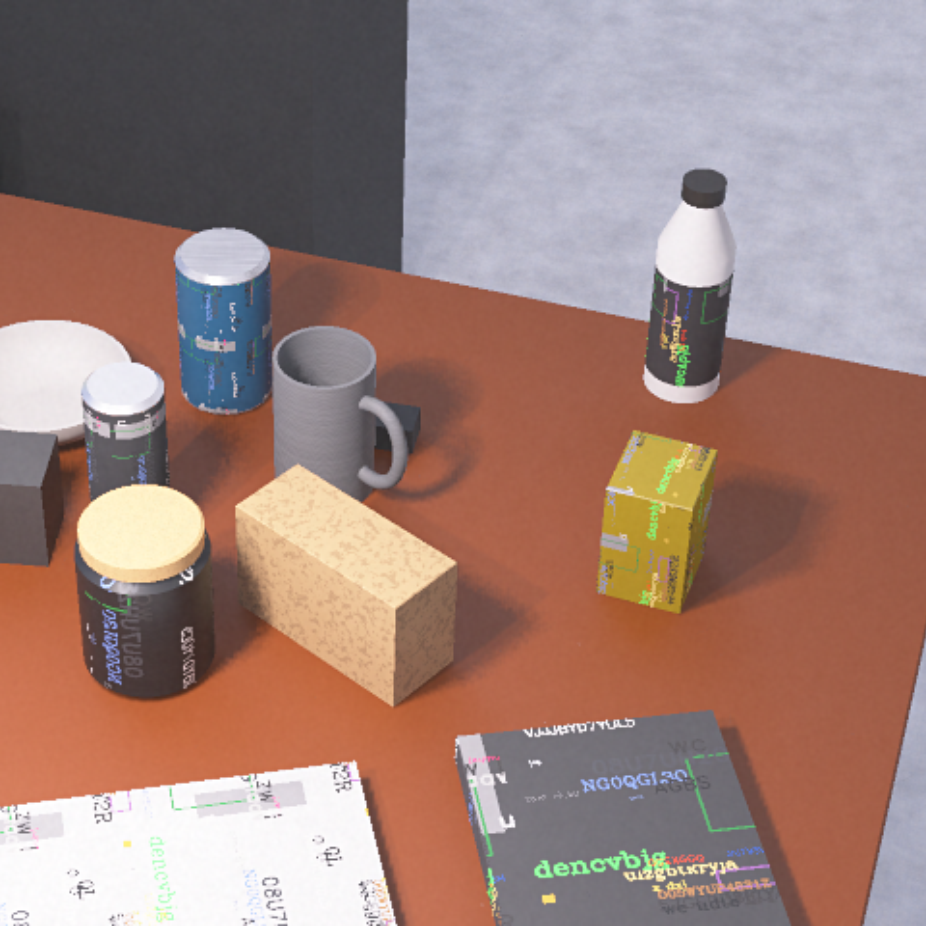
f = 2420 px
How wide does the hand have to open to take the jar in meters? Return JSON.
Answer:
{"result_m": 0.08}
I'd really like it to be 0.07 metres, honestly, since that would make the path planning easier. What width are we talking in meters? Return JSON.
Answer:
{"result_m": 0.08}
